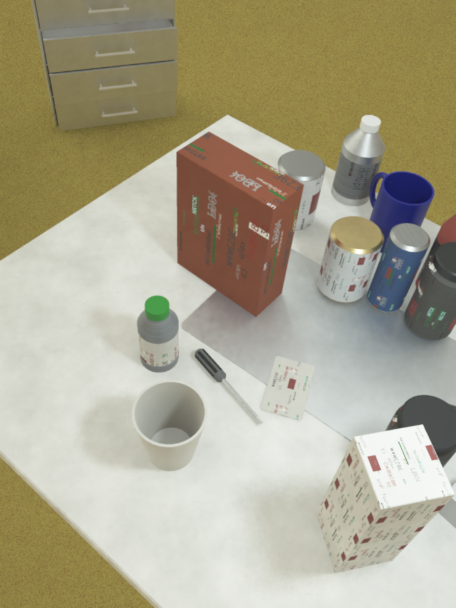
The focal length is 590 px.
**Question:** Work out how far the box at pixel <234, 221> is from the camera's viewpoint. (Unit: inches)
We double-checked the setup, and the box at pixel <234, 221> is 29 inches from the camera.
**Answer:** 29

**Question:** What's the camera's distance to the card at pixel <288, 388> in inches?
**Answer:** 30

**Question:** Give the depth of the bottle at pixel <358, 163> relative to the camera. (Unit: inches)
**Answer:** 36.8

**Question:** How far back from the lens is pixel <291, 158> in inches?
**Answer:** 35.3

